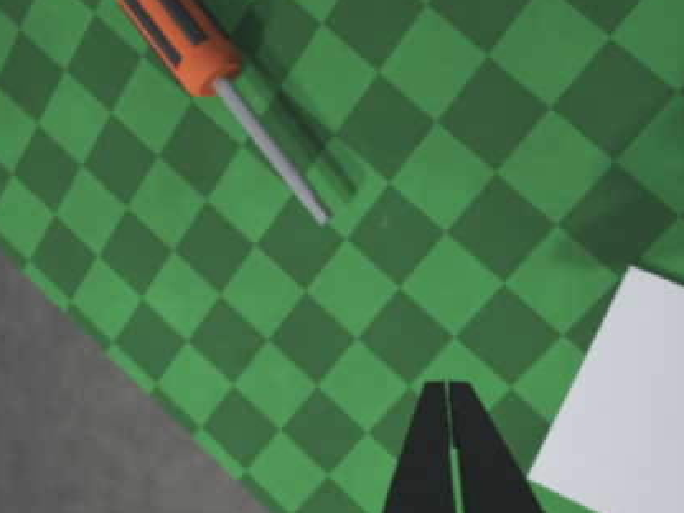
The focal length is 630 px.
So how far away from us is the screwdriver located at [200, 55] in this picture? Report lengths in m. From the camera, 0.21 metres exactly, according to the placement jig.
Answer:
The distance from the camera to the screwdriver located at [200, 55] is 0.21 metres.
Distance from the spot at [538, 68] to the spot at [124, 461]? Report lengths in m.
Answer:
From the spot at [124, 461] to the spot at [538, 68] it is 1.21 metres.
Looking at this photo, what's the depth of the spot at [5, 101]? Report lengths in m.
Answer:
The spot at [5, 101] sits 0.27 metres from the camera.
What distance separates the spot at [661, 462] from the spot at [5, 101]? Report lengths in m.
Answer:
Taking depth into account, the spot at [661, 462] and the spot at [5, 101] are 0.28 metres apart.
